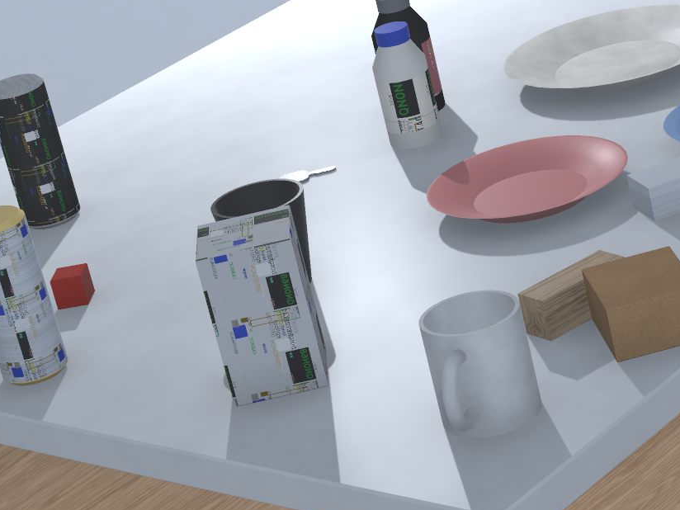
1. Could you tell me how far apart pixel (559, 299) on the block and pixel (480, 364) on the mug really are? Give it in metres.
about 0.15 metres
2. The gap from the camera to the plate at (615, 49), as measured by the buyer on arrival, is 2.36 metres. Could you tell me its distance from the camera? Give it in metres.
2.36 metres
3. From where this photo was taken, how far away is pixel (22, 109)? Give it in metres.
about 2.23 metres
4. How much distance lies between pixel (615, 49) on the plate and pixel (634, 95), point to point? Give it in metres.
about 0.13 metres
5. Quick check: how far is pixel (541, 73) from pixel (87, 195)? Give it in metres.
about 0.44 metres
